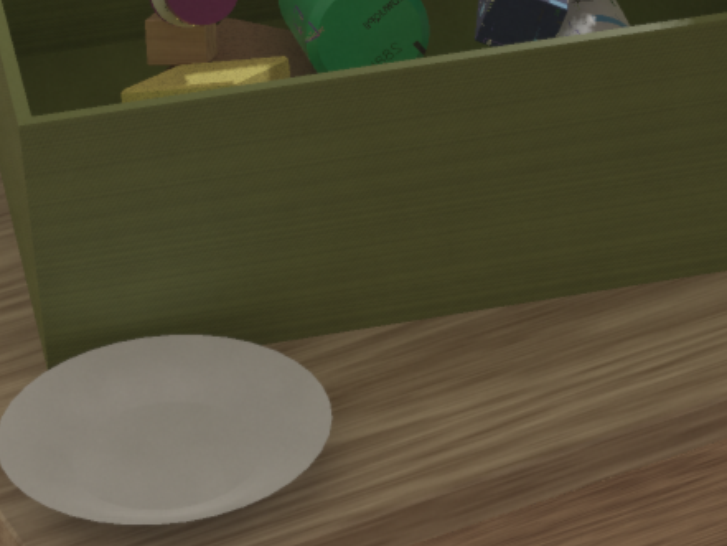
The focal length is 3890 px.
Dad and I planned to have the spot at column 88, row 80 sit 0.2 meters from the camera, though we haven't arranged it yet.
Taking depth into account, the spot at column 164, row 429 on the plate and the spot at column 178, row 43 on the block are 0.38 meters apart.
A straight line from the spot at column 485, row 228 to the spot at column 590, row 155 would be 0.08 meters long.
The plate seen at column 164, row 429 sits 2.21 meters from the camera.
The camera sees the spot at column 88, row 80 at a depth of 2.57 meters.
